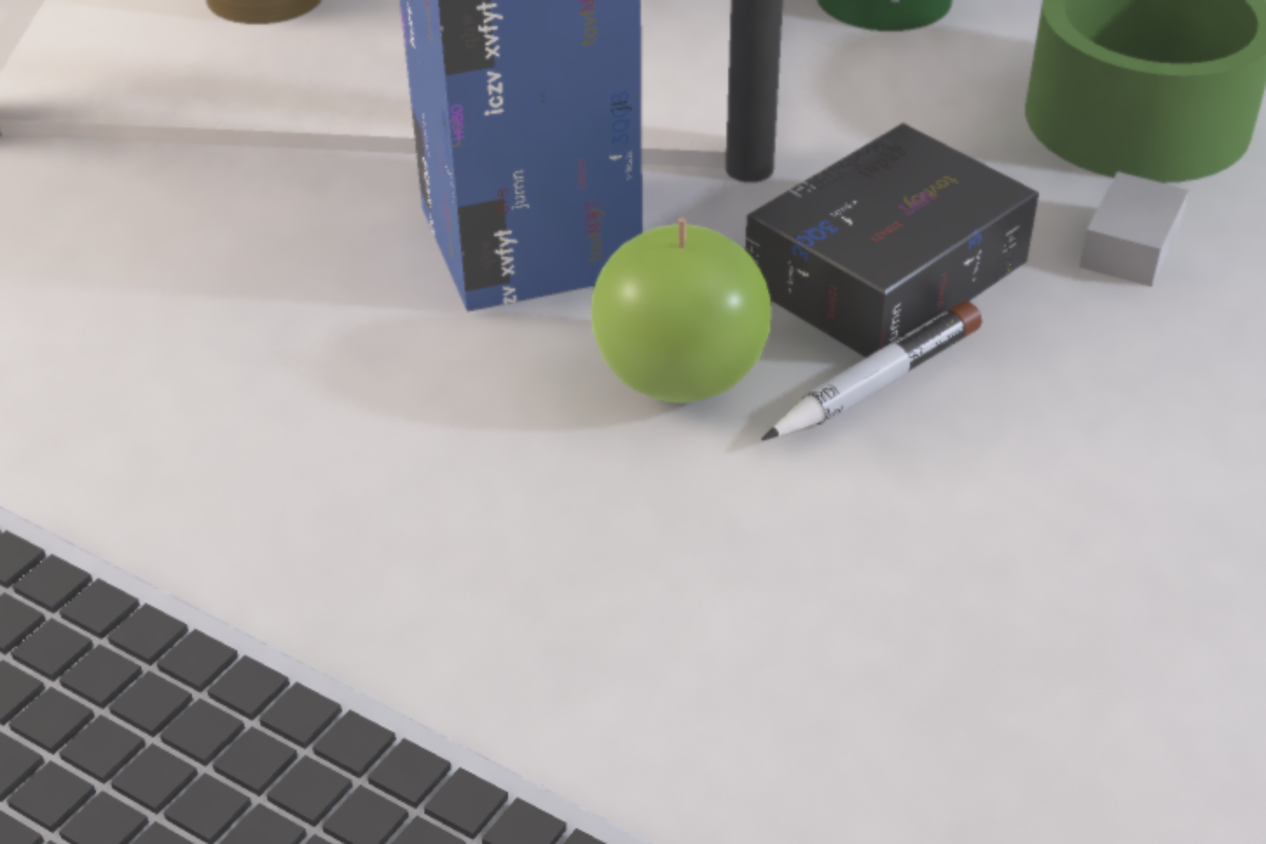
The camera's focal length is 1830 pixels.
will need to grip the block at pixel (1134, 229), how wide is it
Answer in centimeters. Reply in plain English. Something like 3 cm.
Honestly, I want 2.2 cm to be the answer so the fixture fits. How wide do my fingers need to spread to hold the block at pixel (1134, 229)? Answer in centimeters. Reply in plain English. About 3 cm across.
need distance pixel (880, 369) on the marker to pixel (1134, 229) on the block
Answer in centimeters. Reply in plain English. Approximately 12.3 cm.
